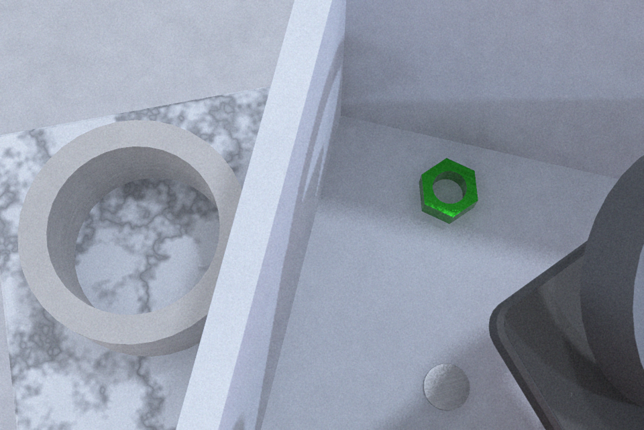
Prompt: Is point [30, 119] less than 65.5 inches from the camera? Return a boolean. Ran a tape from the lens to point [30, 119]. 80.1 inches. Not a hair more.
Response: false

